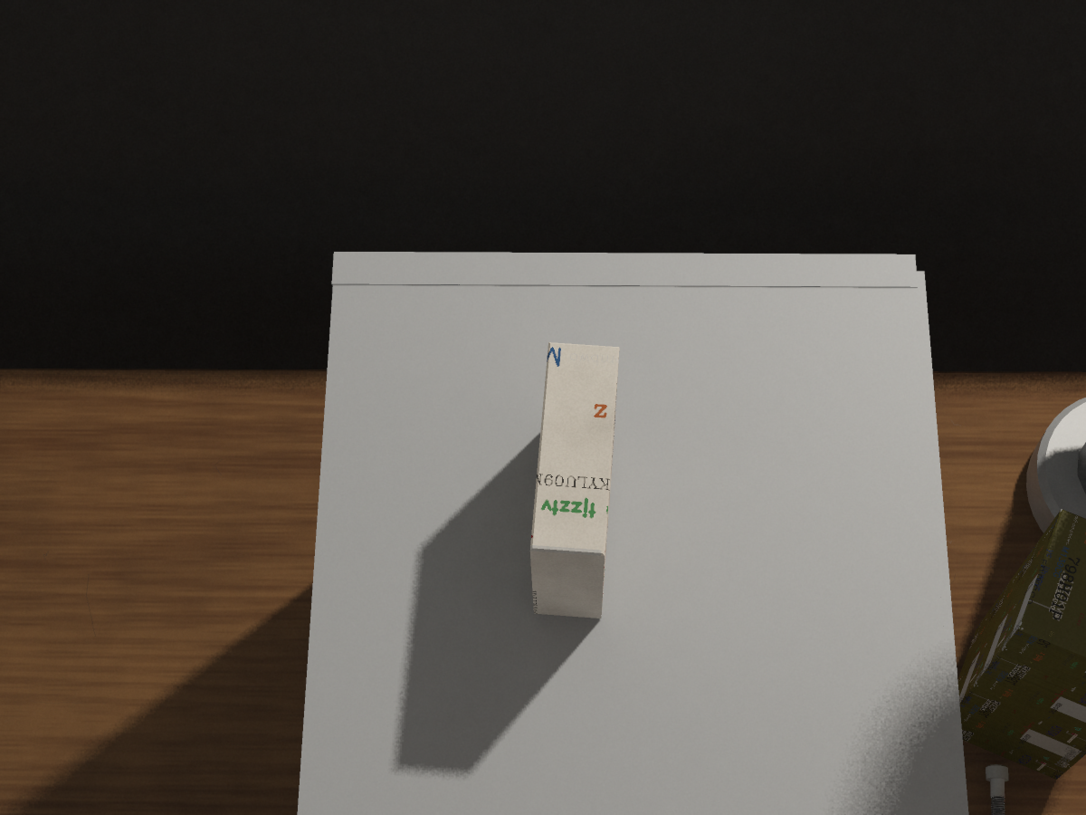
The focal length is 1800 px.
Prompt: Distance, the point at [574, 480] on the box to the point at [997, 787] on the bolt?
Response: 46.6 centimetres

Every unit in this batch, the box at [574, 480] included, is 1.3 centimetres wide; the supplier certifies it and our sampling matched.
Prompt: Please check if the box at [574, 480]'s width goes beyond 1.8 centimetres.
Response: No

